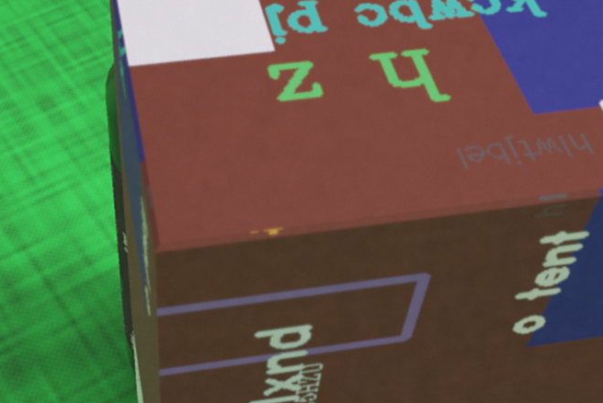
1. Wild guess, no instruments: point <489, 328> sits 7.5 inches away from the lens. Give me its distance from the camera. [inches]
around 6.6 inches
